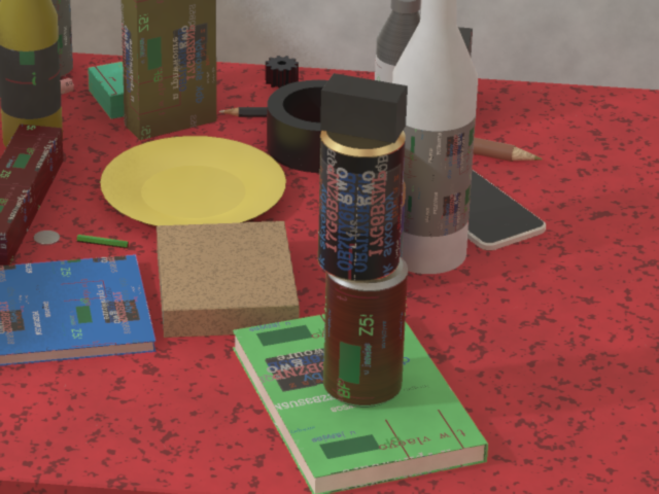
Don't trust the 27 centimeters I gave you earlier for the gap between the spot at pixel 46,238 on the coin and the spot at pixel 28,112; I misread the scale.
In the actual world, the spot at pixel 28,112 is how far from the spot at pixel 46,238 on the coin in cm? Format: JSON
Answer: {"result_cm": 17}
